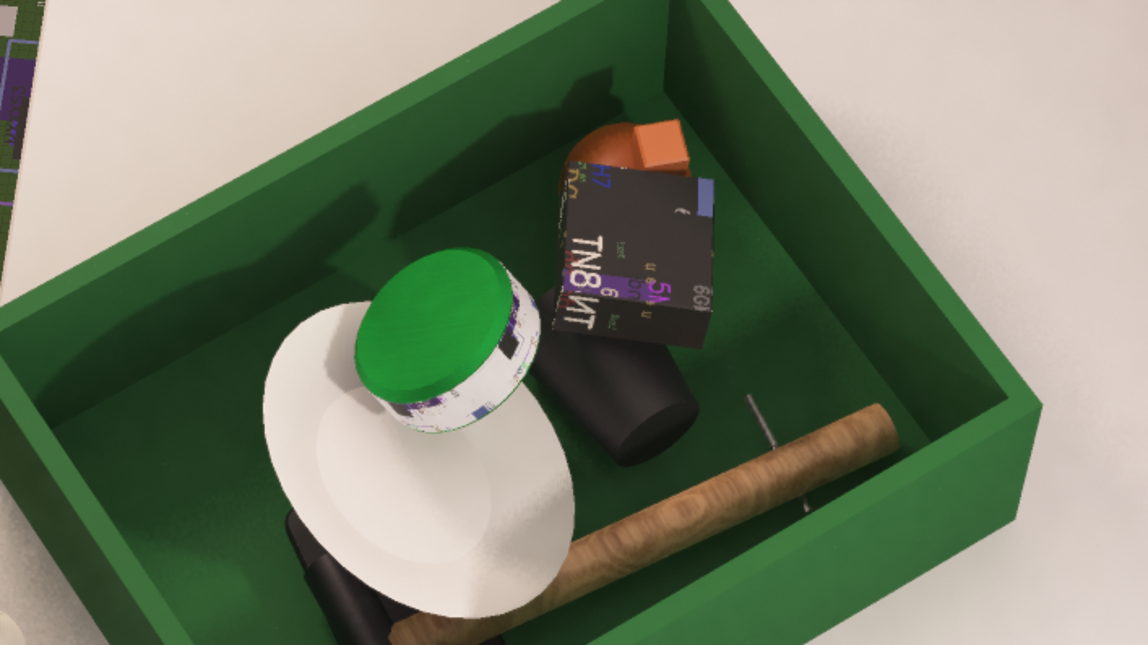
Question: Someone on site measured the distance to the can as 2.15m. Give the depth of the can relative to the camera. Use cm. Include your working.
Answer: Distance ≈ 215.0 cm (your figure)
No estimate is needed, so the answer is 215.0 cm.
